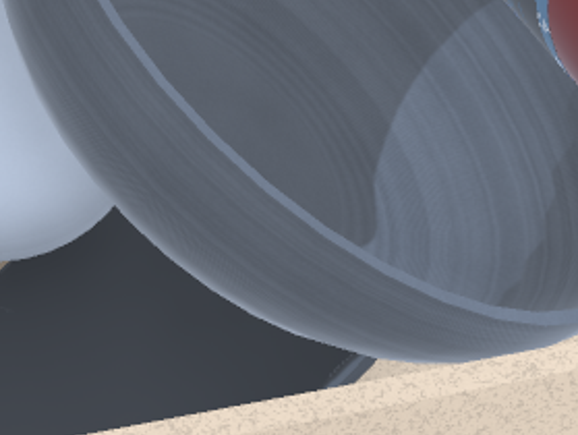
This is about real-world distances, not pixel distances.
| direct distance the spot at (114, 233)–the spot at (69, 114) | 0.11 m. |
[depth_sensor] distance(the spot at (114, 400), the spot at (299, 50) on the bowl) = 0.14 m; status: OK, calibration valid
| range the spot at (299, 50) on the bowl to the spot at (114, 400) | 0.14 m. |
